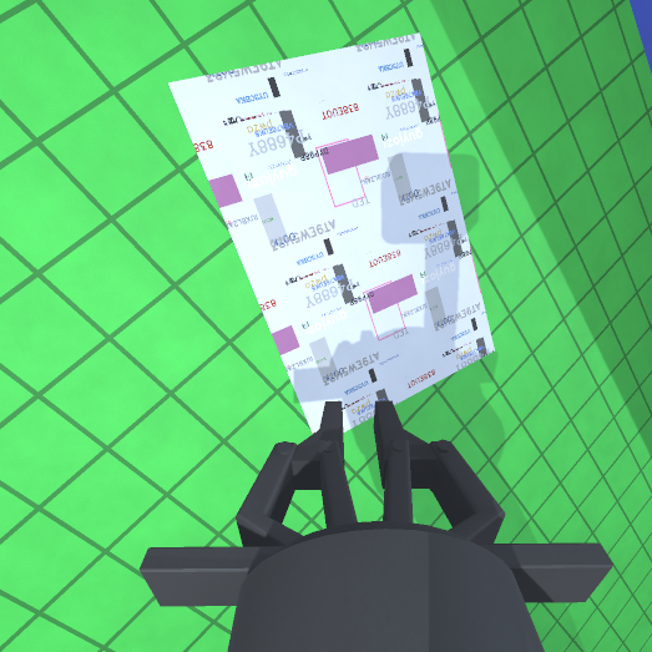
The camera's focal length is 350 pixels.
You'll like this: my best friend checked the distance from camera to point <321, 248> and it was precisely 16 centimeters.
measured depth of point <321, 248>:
16 centimeters
